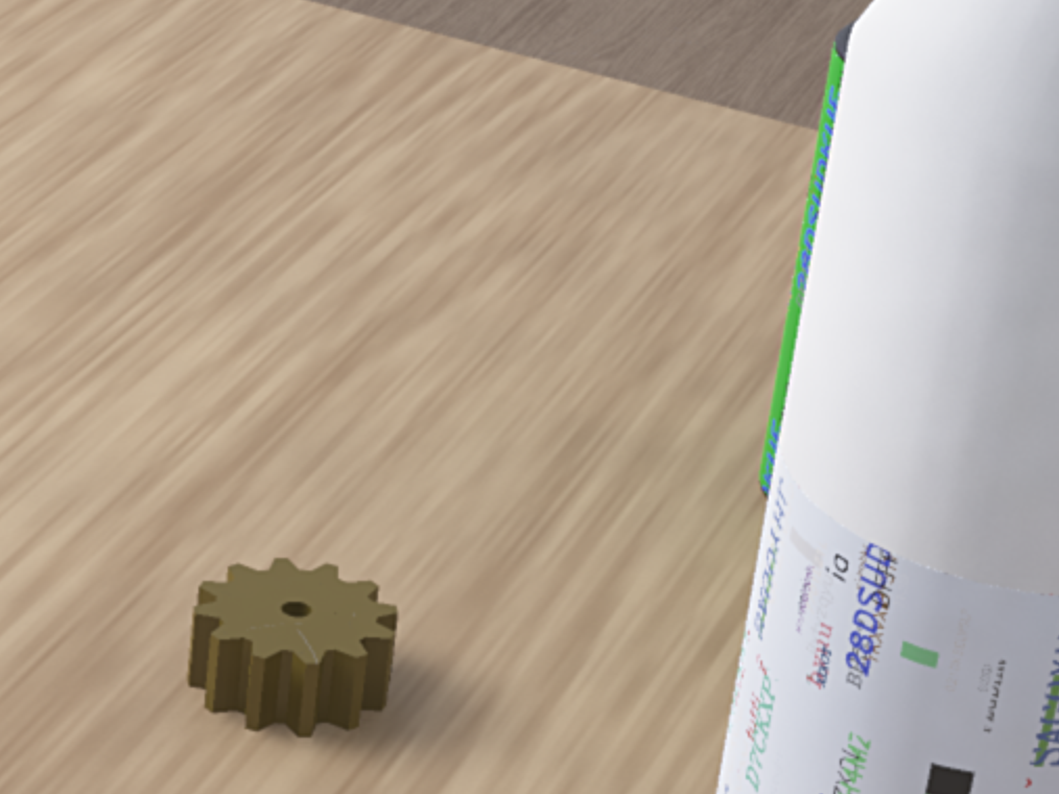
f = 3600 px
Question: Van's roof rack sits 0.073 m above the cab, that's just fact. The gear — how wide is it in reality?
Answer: 0.047 m.

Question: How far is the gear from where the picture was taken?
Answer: 0.829 m.

